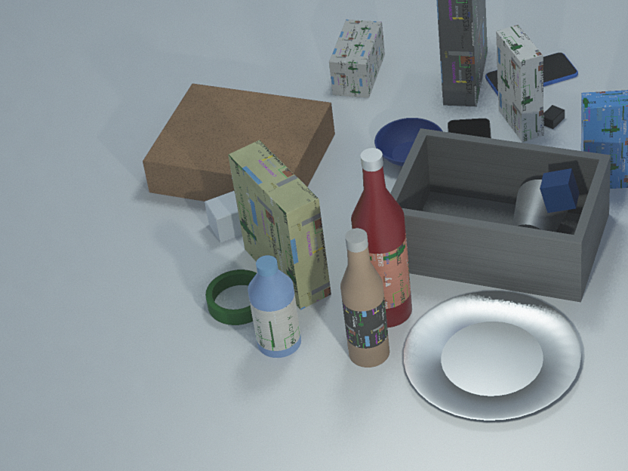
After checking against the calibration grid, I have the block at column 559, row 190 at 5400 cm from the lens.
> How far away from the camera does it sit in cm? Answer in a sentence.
It looks closer to 245 cm, so I'd double-check that 5400 cm.
